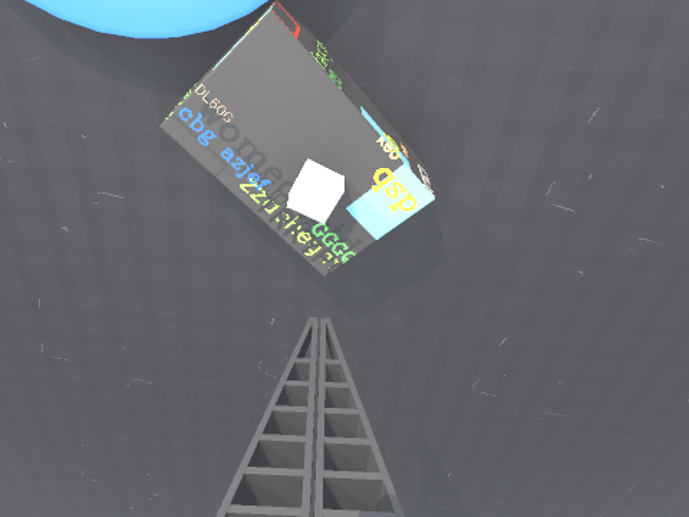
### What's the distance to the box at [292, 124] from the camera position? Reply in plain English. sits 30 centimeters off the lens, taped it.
The box at [292, 124] is at a depth of 30 centimeters.

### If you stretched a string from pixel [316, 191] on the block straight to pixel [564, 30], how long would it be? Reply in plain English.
The straight-line distance between pixel [316, 191] on the block and pixel [564, 30] is 18.9 centimeters.

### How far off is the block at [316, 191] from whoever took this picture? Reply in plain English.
The block at [316, 191] is at a depth of 30.1 centimeters.

